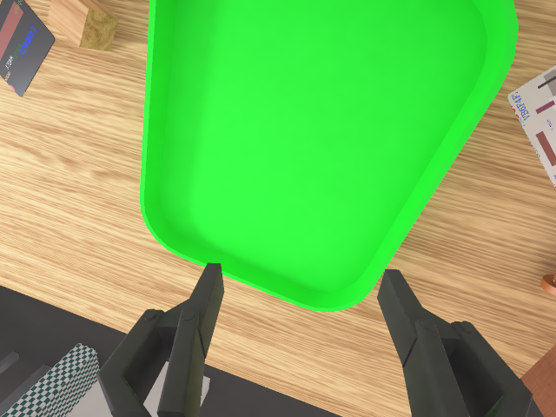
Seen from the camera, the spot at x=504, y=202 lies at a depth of 21.3 centimeters.
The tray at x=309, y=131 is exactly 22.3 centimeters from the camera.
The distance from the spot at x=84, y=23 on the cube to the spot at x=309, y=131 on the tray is 19.3 centimeters.
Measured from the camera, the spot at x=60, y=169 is 30.9 centimeters away.
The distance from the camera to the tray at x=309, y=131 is 22.3 centimeters.
